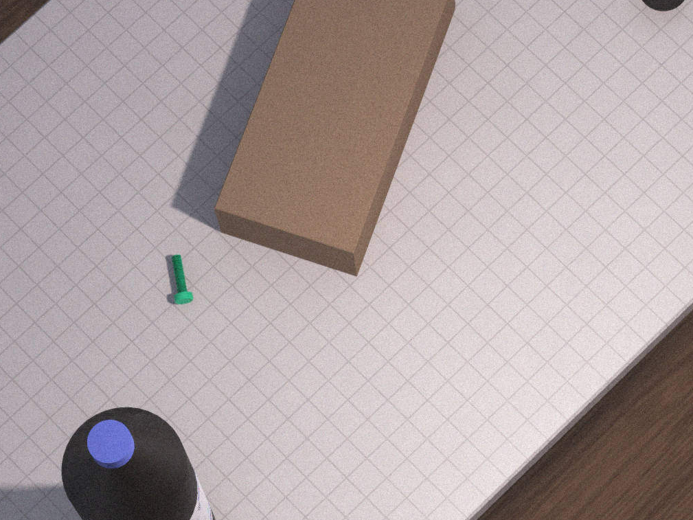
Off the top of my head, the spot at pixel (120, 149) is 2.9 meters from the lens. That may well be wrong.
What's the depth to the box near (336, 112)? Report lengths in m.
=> 2.18
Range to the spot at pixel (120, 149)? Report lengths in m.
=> 2.25
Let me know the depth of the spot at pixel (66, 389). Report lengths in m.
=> 2.19
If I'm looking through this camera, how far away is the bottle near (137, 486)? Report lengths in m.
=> 1.89
